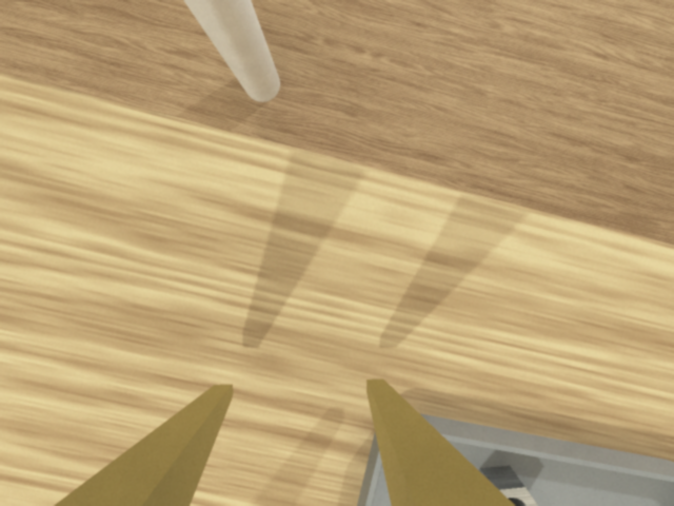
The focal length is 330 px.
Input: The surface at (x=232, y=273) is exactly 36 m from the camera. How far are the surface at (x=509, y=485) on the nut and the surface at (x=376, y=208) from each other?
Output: Around 0.141 m, point to point.
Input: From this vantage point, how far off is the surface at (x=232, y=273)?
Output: It looks closer to 0.153 m, so I'd double-check that 36 m.
